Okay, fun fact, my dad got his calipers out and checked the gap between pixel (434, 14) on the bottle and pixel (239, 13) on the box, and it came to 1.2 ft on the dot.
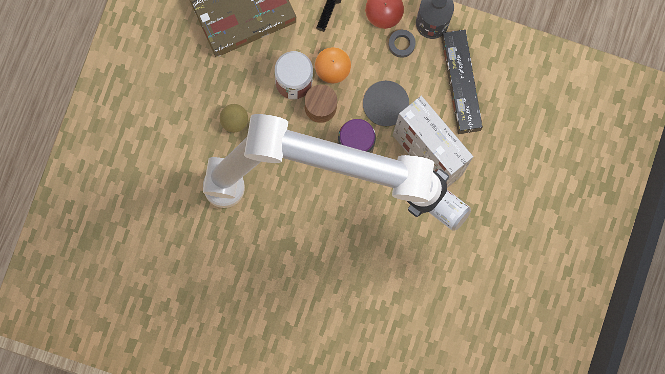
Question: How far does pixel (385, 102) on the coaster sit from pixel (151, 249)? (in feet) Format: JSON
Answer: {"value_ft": 1.7}

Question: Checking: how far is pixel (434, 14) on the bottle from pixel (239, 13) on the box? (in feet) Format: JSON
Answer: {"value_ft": 1.2}

